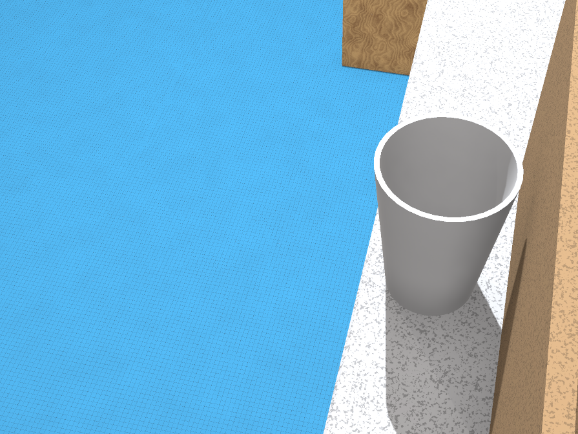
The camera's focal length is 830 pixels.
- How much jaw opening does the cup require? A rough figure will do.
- 7 cm.
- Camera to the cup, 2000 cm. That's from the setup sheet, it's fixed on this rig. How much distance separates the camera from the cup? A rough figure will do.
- It looks closer to 49 cm, so I'd double-check that 2000 cm.
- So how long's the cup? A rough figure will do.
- 11 cm.
